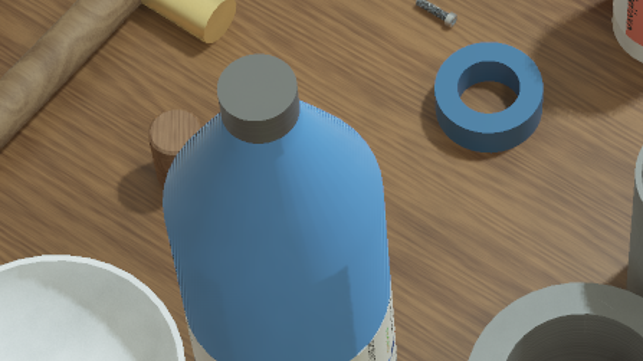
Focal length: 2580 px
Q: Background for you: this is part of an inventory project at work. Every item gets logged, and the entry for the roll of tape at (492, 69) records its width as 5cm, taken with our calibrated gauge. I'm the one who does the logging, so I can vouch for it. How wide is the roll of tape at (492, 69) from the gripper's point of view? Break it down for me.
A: Actual span ≈ 5.0 cm (given)
No estimate is needed, so the answer is 5.0 cm.
